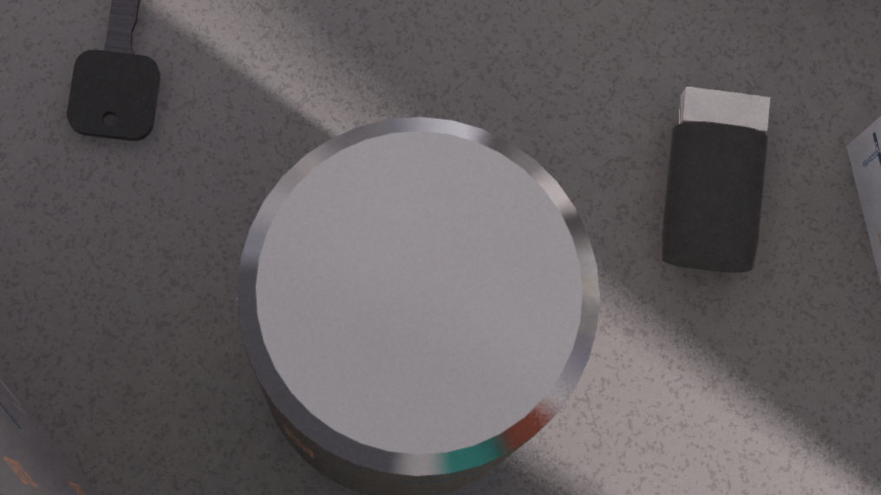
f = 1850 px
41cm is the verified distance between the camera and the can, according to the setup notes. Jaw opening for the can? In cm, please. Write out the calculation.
Distance from the camera = 41.0 cm (from the question)
Edges: (255, 373), (586, 231)
Apparent size = √((586 − 255)² + (373 − 231)²) = 360 px
Real size = distance from the camera × apparent size ÷ focal length = 41.0 × 360 ÷ 1850 = 8.0 cm
